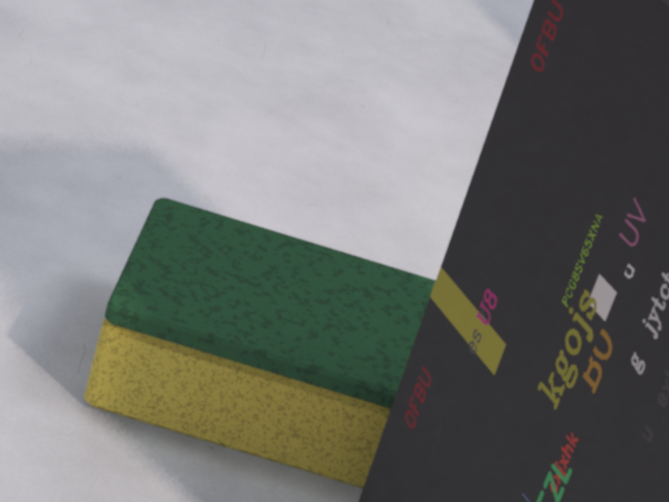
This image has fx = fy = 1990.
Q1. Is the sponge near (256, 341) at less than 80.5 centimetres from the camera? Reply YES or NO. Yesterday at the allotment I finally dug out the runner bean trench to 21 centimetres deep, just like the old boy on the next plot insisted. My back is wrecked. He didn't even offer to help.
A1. YES

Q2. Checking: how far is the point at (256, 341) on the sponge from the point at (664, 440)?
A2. 15 centimetres

